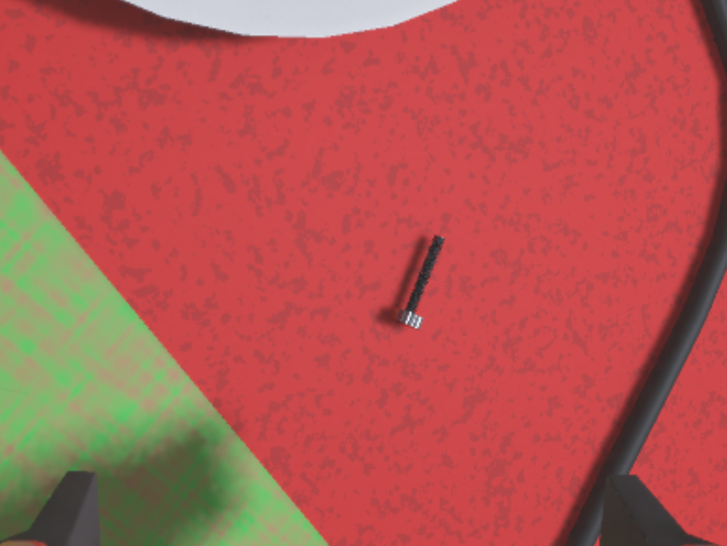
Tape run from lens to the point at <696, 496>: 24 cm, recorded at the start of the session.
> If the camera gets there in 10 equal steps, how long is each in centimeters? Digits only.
2.4
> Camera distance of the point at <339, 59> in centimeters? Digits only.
18.7
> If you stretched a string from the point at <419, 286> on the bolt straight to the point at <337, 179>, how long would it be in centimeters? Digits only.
2.6
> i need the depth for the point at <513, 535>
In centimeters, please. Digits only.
21.6
